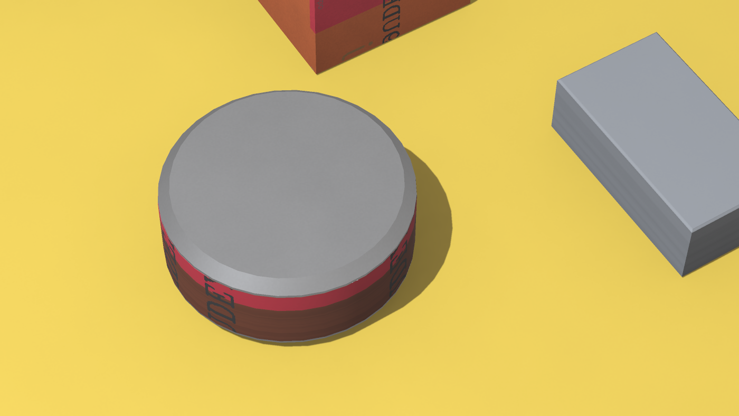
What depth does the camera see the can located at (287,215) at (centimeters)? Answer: 64.9
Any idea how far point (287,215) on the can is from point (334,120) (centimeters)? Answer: 4.2
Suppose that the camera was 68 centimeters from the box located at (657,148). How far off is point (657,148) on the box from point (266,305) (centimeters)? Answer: 14.5
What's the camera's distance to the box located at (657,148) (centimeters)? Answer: 68
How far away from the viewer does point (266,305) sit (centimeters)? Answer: 64.3
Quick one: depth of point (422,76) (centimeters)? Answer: 73.4
